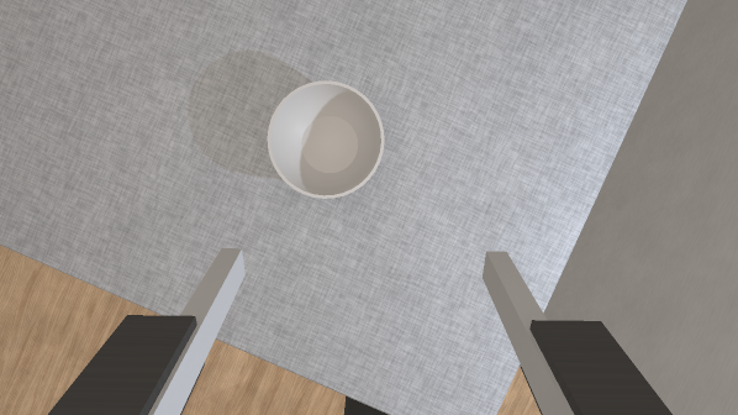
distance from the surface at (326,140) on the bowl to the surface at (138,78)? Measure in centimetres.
About 20.7 cm apart.
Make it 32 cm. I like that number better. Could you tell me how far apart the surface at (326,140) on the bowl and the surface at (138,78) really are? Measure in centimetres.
That's roughly 20.7 cm.
